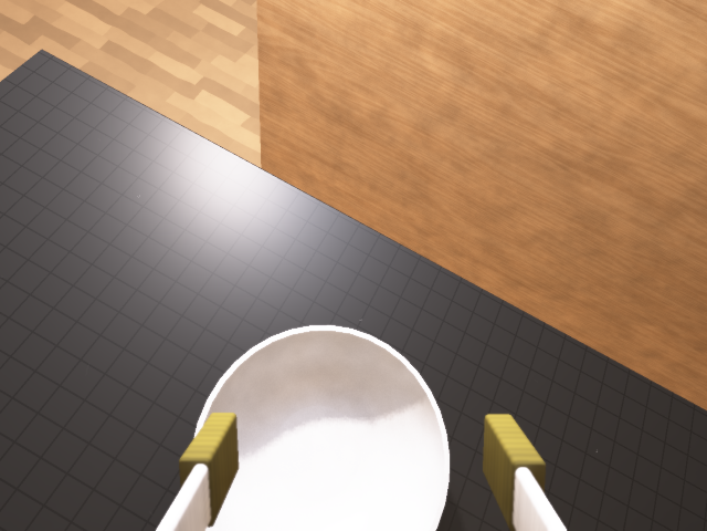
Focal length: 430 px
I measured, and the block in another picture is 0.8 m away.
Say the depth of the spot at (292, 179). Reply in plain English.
I'd say 1.02 m.
